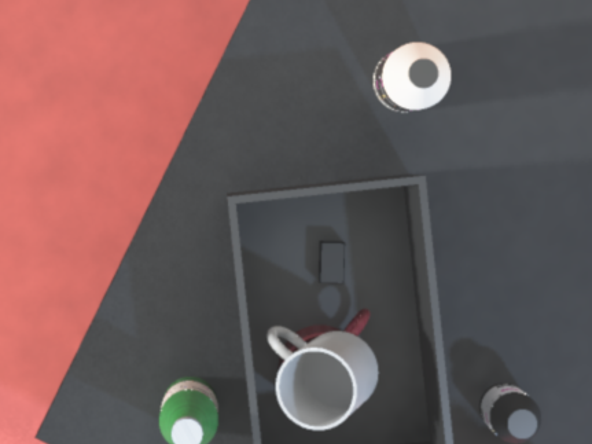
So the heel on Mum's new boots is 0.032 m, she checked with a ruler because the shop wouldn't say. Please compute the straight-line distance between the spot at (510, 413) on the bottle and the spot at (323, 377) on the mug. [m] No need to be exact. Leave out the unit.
0.2
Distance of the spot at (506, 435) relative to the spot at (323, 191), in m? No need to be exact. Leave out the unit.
0.3
